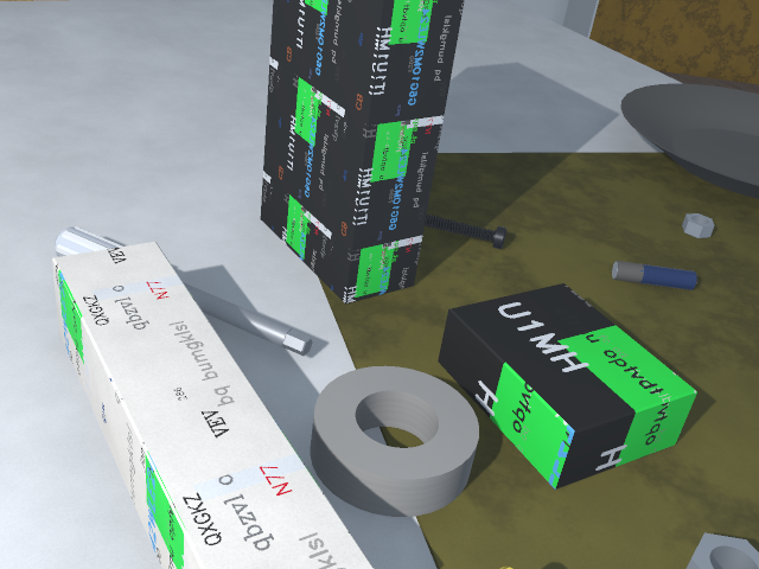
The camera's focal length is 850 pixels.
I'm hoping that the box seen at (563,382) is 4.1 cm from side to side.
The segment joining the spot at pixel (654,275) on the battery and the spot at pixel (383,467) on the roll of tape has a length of 23.2 cm.
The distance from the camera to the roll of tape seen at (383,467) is 29.9 cm.
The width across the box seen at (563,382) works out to 9 cm.
